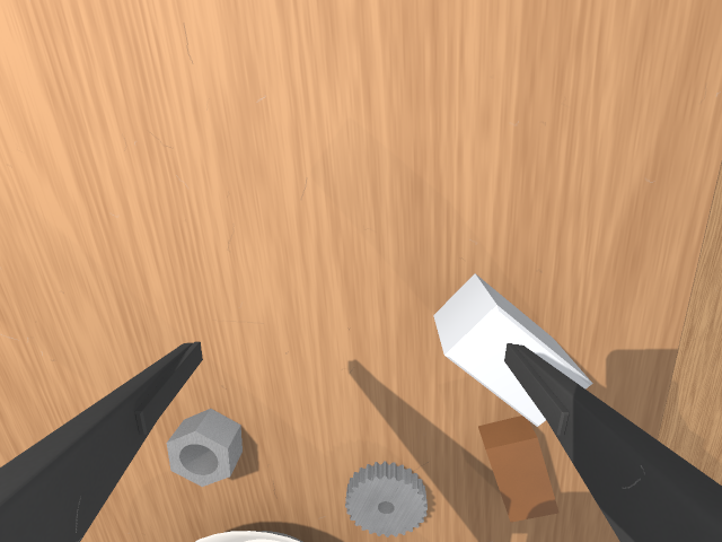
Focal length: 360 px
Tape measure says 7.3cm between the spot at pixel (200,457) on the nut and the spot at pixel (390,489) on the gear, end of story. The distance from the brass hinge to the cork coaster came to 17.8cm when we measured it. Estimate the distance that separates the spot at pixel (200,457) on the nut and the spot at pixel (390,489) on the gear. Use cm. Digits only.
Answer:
7.3
